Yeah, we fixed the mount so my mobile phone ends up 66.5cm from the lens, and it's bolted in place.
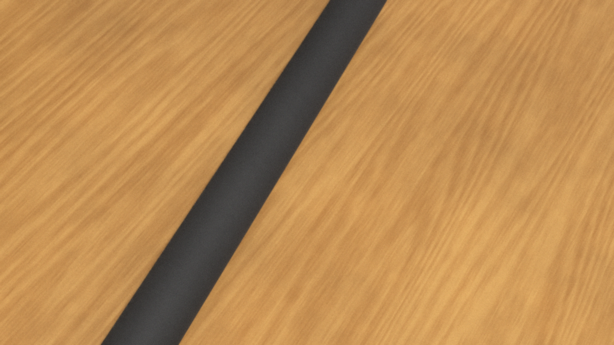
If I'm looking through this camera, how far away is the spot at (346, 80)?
Roughly 64.5cm.
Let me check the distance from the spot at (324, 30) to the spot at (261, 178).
My estimate is 10.7cm.
